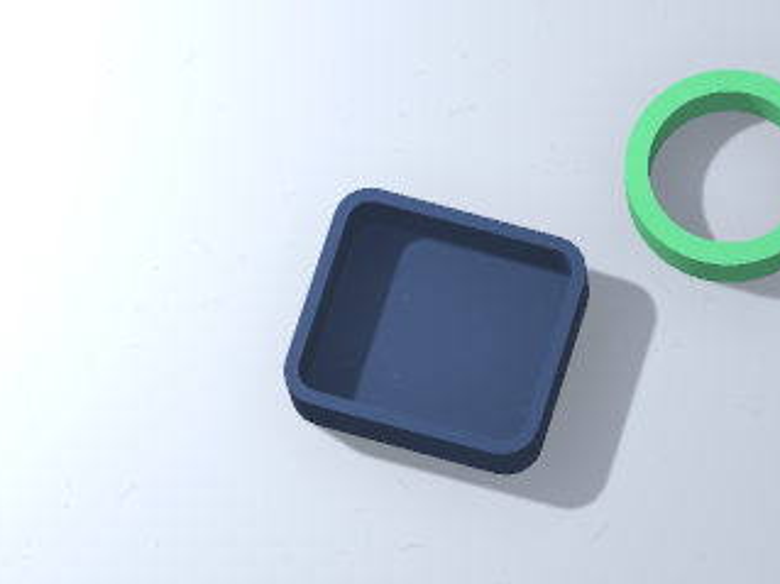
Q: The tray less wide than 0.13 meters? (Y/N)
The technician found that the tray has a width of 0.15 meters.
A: N
